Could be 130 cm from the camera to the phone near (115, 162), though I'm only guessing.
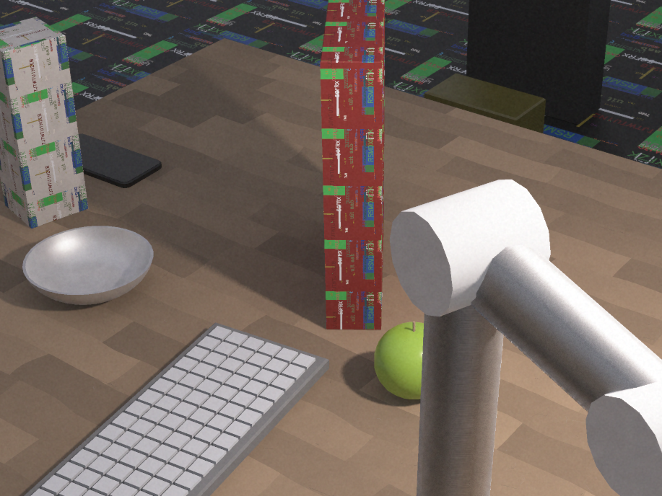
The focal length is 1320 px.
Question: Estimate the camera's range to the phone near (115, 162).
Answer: 160.8 cm

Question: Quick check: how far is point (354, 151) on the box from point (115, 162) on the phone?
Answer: 48.9 cm

